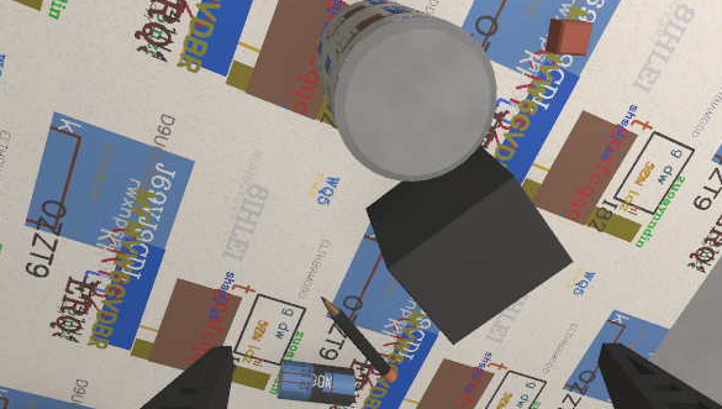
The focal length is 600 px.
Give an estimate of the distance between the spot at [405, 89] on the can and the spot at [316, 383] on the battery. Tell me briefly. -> About 24 centimetres apart.
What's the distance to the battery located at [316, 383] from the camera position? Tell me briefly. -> 40 centimetres from the camera.
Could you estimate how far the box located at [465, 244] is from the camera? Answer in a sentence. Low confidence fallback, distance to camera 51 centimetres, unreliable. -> It's roughly 30.6 centimetres from the lens.
